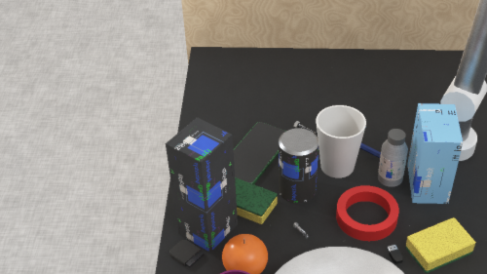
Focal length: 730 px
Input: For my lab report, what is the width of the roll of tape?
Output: For the roll of tape, the width is 10.1 cm.
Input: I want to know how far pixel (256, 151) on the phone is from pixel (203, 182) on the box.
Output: Straight-line distance, pixel (256, 151) on the phone to pixel (203, 182) on the box: 28.5 cm.
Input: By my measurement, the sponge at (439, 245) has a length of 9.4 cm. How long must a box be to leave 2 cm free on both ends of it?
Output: It works out to 13.4 cm.
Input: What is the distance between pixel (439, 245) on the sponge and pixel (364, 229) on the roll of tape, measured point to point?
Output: Pixel (439, 245) on the sponge and pixel (364, 229) on the roll of tape are 11.7 cm apart.
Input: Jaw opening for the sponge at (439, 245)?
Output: Width-wise, the sponge at (439, 245) comes in at 6.2 cm.
